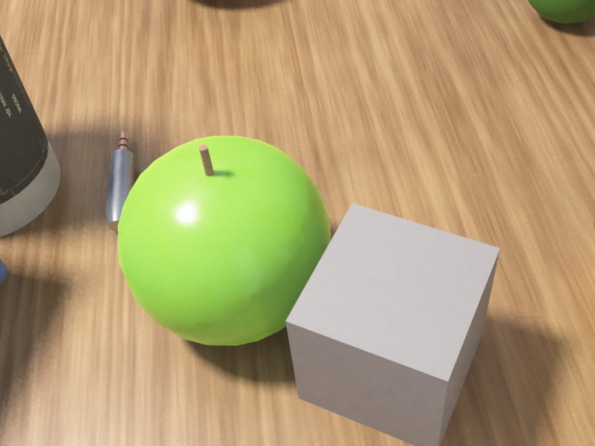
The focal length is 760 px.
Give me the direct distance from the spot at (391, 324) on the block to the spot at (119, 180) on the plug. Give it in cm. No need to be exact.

13 centimeters

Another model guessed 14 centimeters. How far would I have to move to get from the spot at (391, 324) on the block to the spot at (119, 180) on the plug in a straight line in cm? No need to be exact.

13 centimeters

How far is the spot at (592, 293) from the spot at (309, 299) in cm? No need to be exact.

10 centimeters

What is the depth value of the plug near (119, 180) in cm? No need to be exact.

28 centimeters

